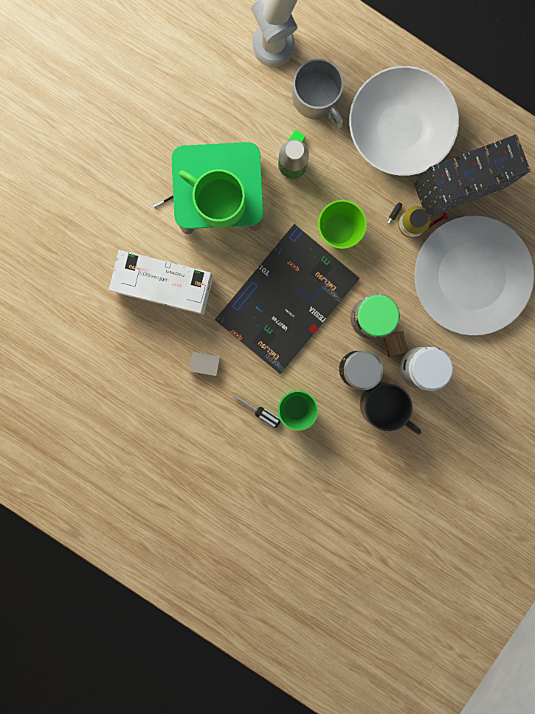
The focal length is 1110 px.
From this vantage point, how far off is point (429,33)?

2.77m.

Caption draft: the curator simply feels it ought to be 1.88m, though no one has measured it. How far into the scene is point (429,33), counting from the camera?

2.77m.

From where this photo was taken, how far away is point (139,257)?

1.87m.

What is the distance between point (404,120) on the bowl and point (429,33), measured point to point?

0.91m.

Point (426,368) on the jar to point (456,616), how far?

0.47m.

